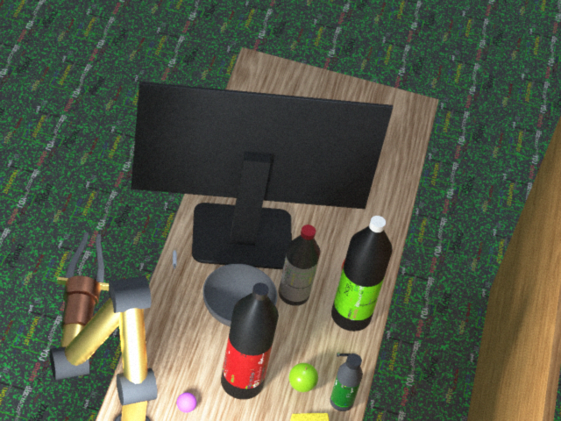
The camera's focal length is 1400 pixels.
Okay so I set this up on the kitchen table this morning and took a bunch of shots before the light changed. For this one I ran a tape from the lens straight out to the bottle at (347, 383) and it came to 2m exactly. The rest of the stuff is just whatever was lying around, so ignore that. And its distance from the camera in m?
2m.
